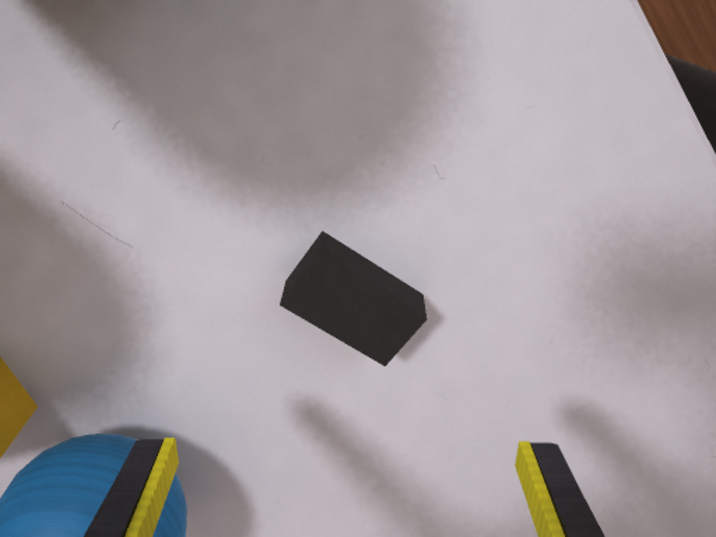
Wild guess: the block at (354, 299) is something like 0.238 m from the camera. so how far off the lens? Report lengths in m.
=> 0.167 m.
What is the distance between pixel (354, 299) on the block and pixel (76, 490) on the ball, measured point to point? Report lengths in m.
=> 0.094 m.
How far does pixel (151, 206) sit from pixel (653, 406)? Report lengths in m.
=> 0.169 m.
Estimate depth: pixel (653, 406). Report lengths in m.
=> 0.2 m.
